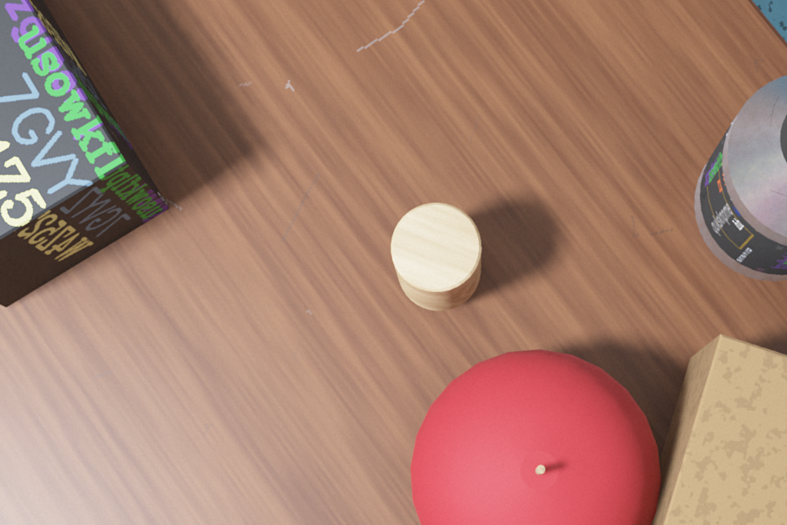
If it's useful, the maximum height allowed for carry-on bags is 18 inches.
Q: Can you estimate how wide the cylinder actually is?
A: 1 inch.
